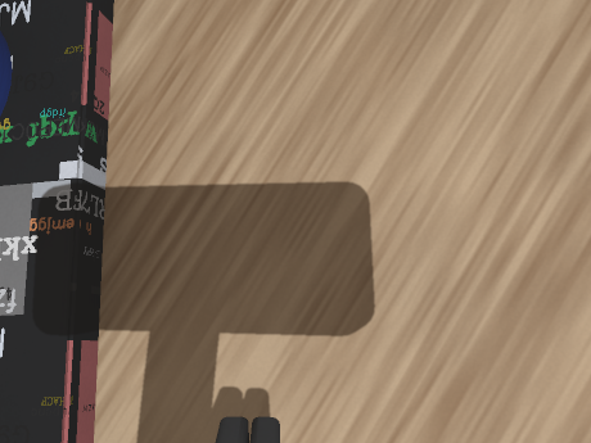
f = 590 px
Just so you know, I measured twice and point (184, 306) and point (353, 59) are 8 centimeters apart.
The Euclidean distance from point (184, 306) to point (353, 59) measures 8 centimeters.
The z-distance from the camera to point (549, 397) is 13 centimeters.
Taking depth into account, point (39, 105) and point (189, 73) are 4 centimeters apart.
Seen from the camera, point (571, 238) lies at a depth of 14 centimeters.
